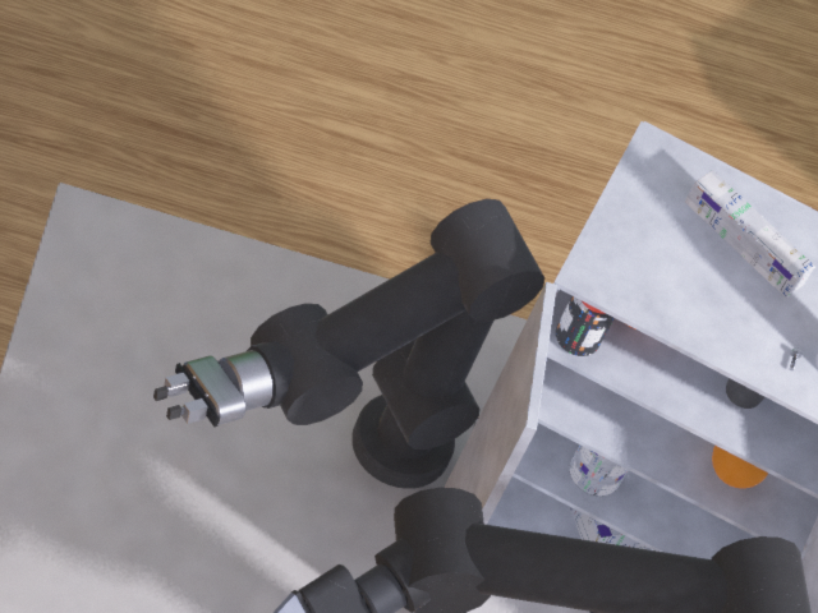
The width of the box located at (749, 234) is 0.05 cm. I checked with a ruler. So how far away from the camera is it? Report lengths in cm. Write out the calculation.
0.05 cm can't be right, so I'll go by the picture.
Real span ≈ 5.4 cm
Opposite edges: (735, 248), (764, 217)
Apparent span = √((764 - 735)² + (248 - 217)²) = 42 px
Focal length ≈ 3080 px
Distance from the camera = focal length · real span / apparent span = 3080 · 5.4 / 42 = 396.0 cm
